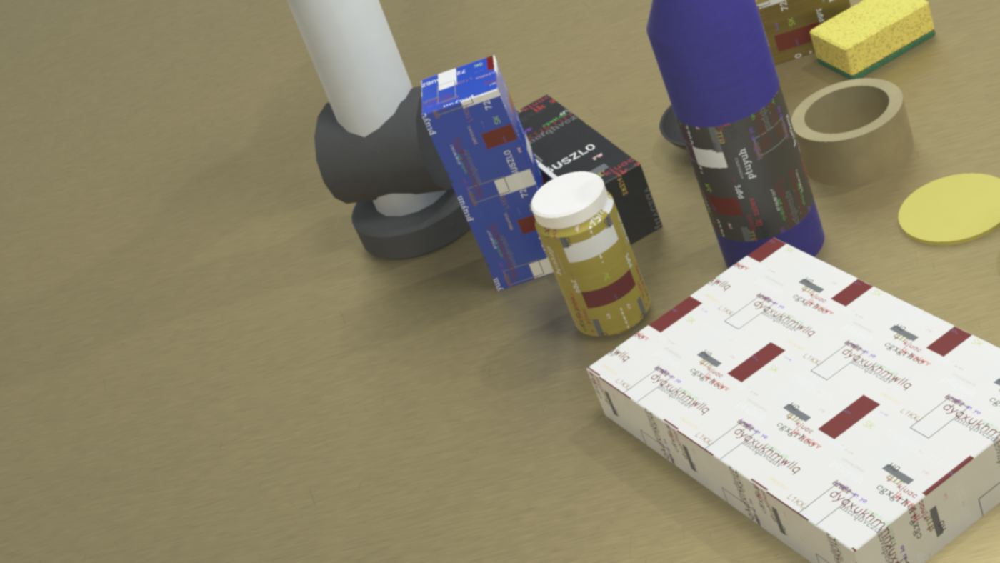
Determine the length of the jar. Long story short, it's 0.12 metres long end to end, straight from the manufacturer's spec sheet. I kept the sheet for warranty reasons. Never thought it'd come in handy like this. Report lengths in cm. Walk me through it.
Real size = 12.0 cm (your figure)
So the length is 12.0 cm.
